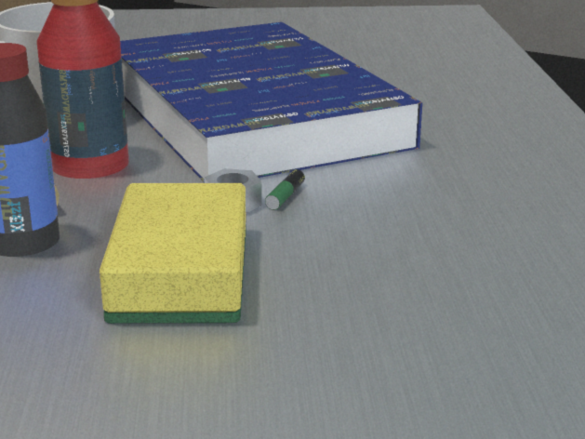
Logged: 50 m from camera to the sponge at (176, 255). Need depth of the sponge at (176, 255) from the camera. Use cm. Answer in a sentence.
That 50 m doesn't fit this picture. I'd estimate 50.4 centimetres.
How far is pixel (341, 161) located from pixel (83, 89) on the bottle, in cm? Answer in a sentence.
It's about 18.3 centimetres.
